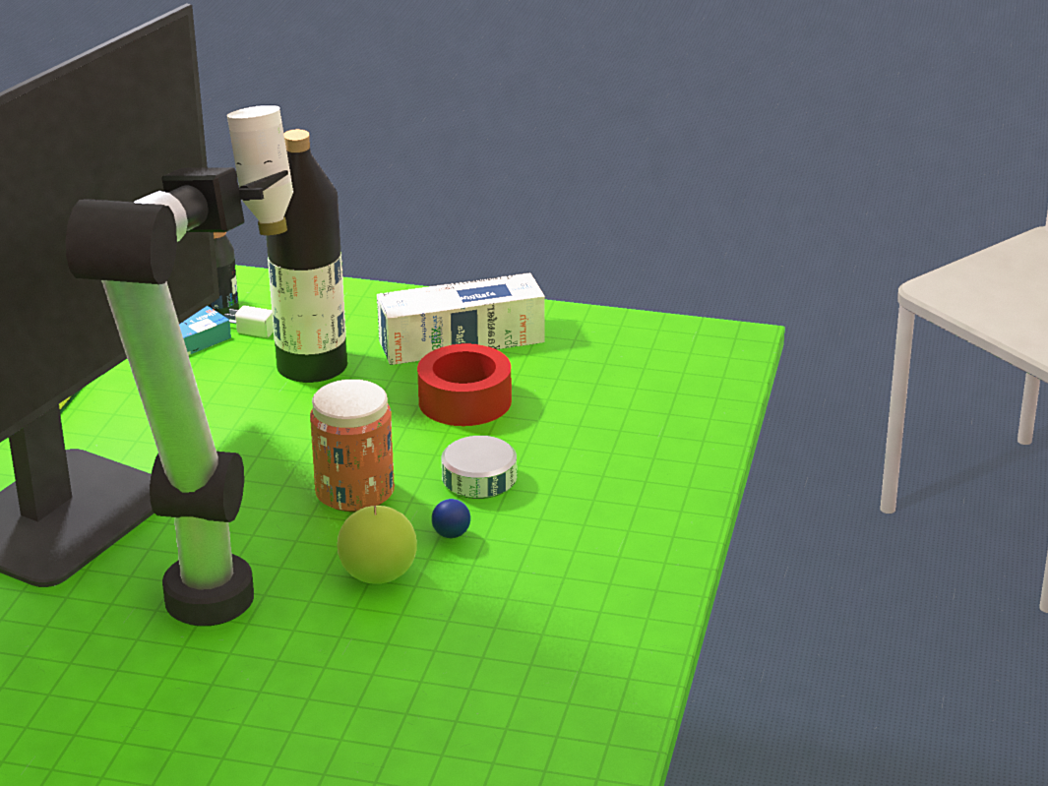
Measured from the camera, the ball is 220 cm away.
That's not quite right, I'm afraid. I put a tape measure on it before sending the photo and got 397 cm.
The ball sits 397 cm from the camera.
